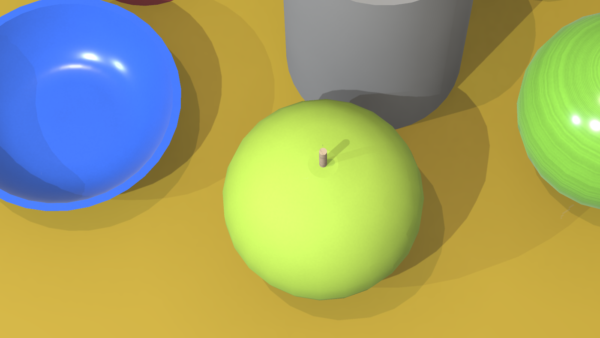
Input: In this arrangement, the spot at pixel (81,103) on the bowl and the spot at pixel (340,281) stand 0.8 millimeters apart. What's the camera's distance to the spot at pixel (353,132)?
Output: 474 millimeters
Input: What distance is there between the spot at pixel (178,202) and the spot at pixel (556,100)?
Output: 143 millimeters
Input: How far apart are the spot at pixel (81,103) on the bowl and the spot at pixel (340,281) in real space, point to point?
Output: I think there's been a mix-up: it looks like 131 millimeters, not 0.8 millimeters.
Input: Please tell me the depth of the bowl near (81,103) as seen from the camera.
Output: 542 millimeters
